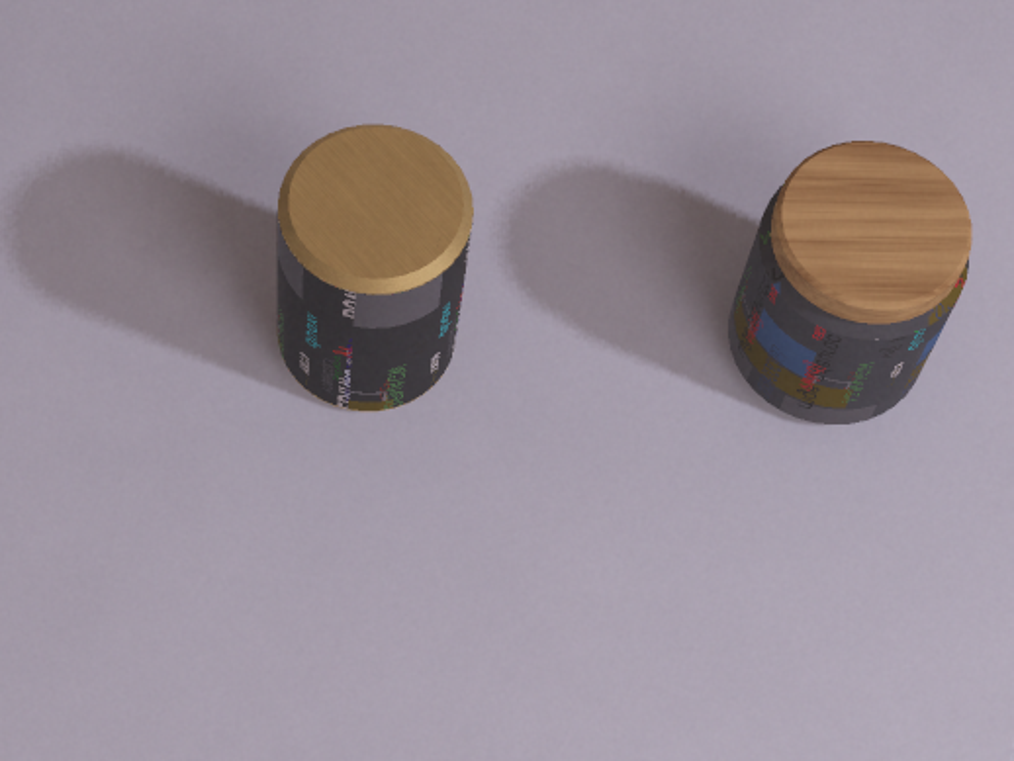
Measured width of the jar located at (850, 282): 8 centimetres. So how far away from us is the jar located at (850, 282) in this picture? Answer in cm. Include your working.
Actual size ≈ 8.0 cm (as stated)
Edges: (756, 236), (942, 329)
Apparent size = sqrt((942 - 756)^2 + (329 - 236)^2) = 208 px
Focal length ≈ 2540 px
Distance = focal length * actual size / apparent size = 2540 * 8.0 / 208 = 97.7 cm
